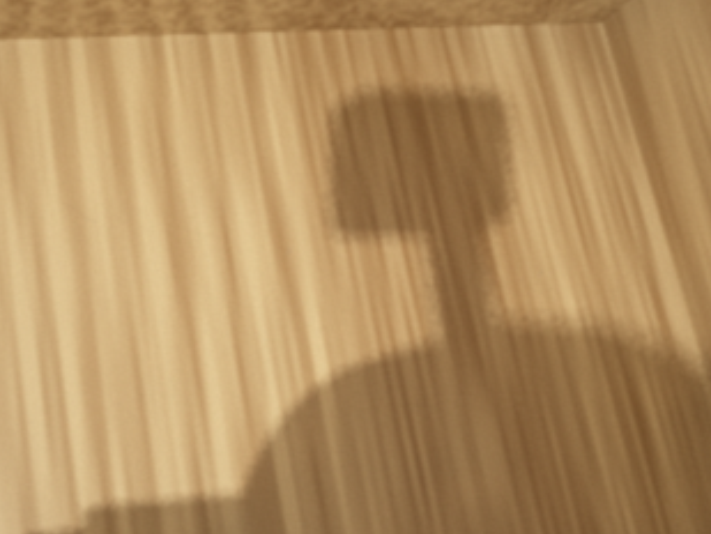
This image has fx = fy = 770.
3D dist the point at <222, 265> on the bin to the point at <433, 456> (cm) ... 7
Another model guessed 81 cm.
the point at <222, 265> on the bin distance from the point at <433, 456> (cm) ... 7
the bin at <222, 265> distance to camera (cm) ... 18.5
